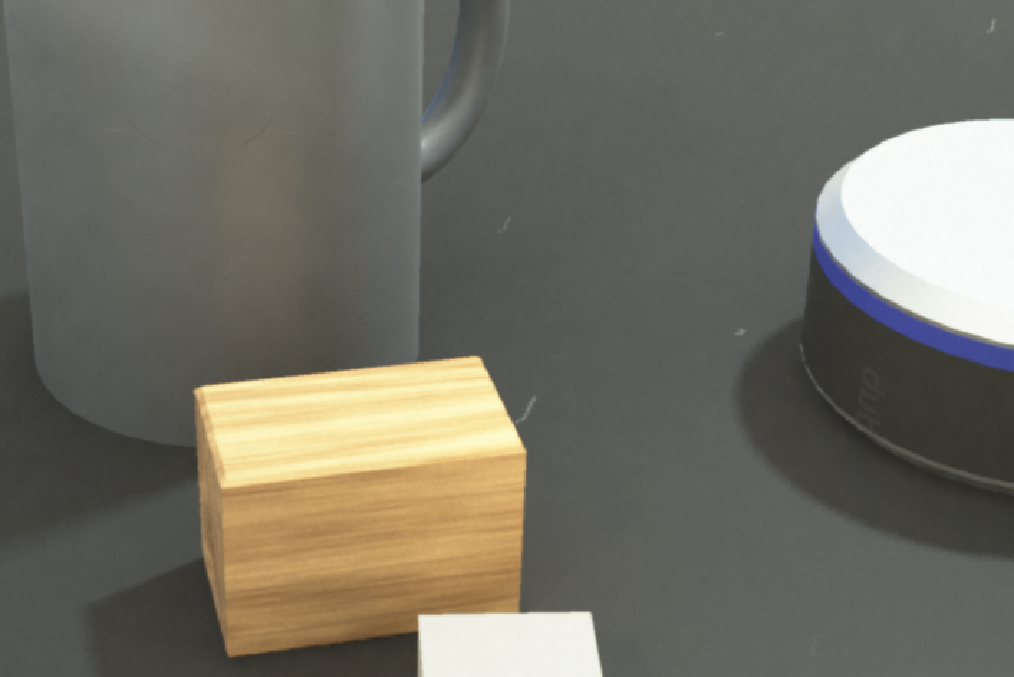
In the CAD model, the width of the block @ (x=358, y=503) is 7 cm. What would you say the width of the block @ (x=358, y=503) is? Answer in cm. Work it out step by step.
Real size = 7.0 cm (from the question)
No estimate is needed, so the answer is 7.0 cm.
